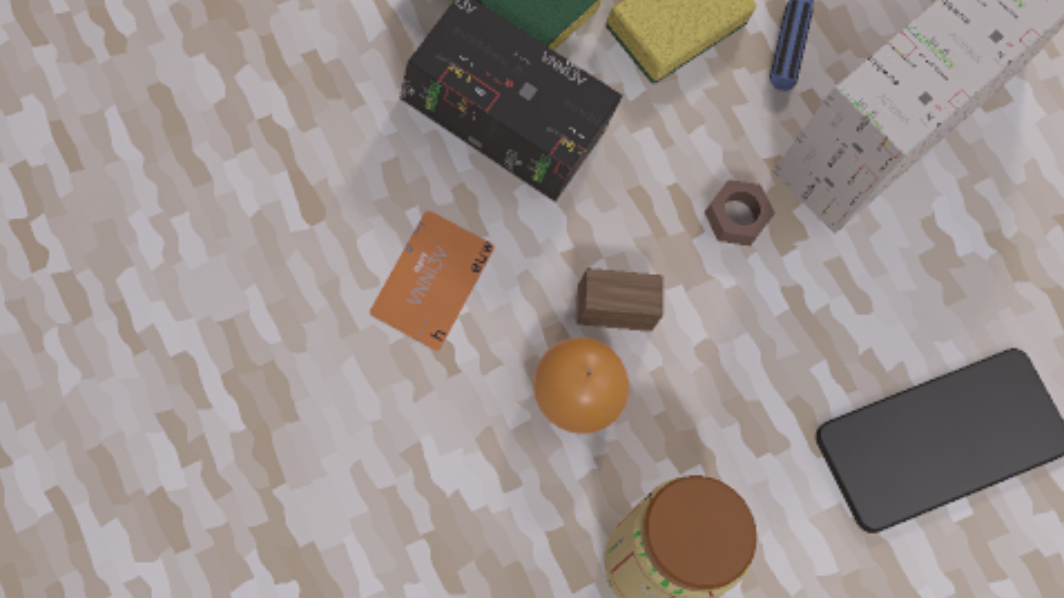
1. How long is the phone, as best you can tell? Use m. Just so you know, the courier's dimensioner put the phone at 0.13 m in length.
0.13
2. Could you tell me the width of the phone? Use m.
0.061
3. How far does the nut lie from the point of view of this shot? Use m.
1.144
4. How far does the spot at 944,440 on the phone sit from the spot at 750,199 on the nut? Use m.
0.165
